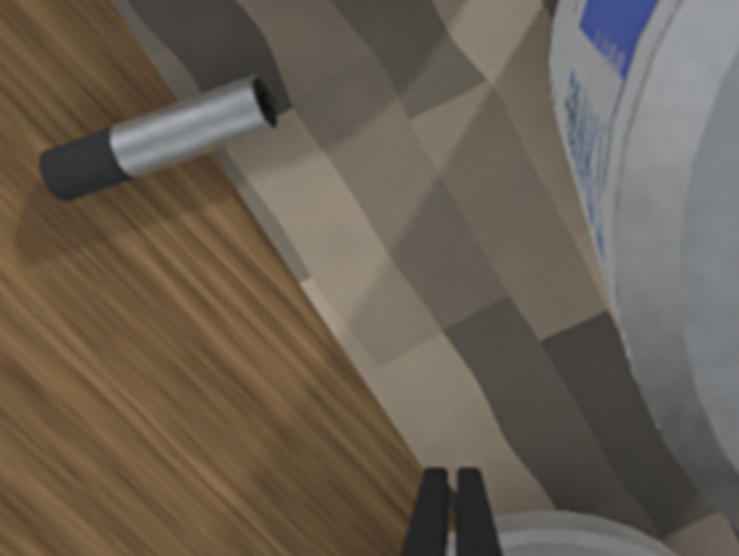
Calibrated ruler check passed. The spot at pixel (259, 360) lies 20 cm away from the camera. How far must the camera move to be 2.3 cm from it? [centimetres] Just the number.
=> 17.7
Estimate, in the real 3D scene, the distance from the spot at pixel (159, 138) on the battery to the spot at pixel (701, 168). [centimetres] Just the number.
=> 12.8
